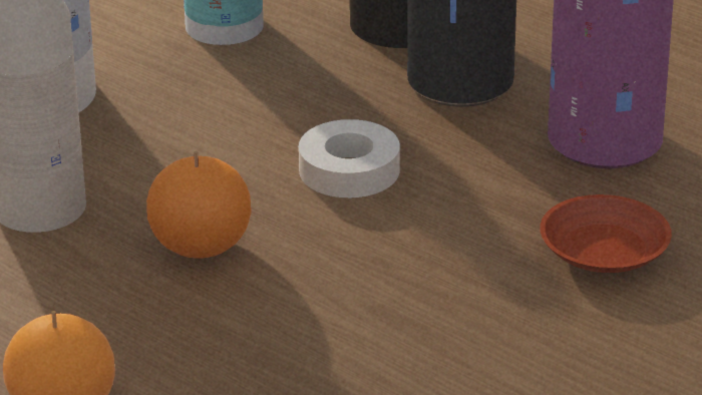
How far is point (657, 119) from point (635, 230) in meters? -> I get 0.09 metres.
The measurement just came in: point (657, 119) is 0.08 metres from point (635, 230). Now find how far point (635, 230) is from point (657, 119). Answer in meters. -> 0.08 metres, as you mentioned.
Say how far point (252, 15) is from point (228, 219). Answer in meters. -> 0.25 metres
